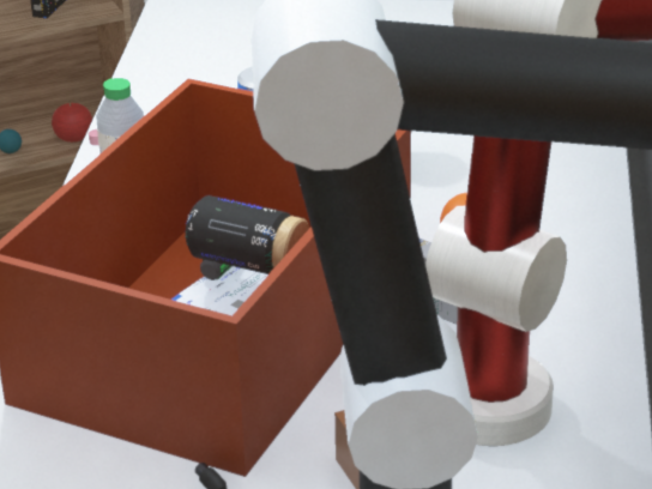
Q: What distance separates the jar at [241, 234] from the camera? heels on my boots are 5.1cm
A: 160.2cm
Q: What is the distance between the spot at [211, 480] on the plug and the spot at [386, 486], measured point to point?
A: 23.6cm
